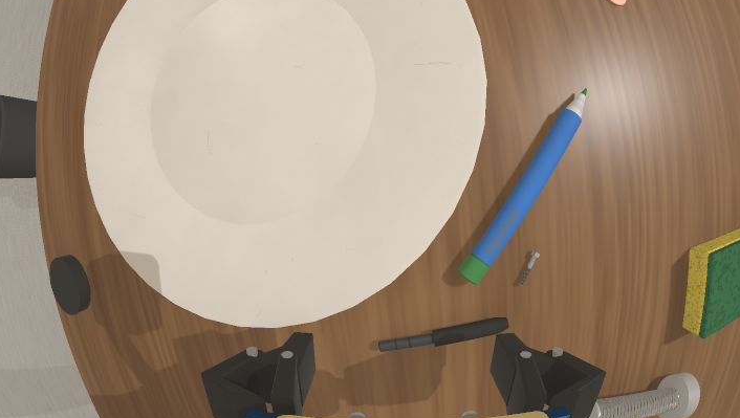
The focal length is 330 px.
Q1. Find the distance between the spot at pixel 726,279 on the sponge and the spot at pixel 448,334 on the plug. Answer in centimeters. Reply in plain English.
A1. Just about 20.3 cm.

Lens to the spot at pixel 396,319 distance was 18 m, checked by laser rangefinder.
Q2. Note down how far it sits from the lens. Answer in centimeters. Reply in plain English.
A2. About 17.6 cm, going by the photo. Is 18 m a typo?

